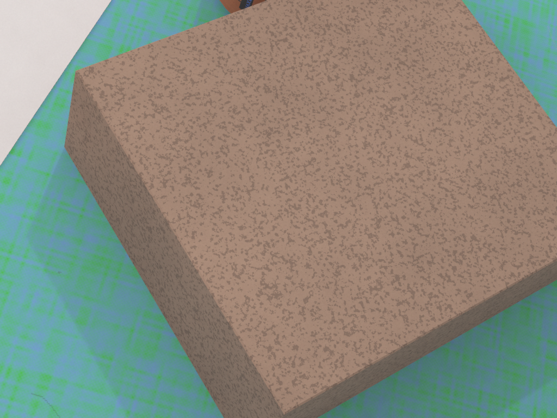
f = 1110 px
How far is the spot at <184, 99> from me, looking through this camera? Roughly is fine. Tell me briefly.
Seen from the camera, the spot at <184, 99> lies at a depth of 22 in.
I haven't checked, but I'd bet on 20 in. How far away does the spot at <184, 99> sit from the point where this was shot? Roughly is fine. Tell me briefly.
In camera coordinates, the spot at <184, 99> has a depth of 22 in.
